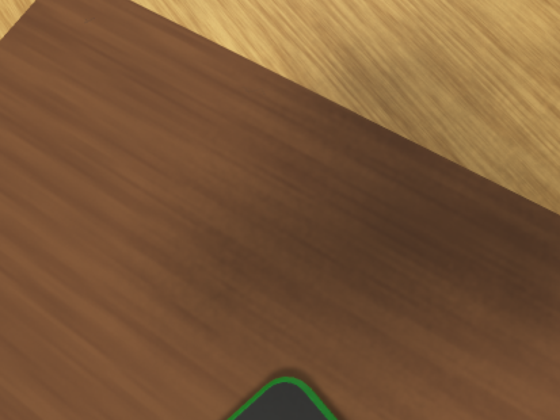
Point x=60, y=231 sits 272mm from the camera.
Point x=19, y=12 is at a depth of 326mm.
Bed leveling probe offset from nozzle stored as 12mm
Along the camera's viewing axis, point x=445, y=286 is 225mm out.
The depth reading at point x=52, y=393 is 245mm.
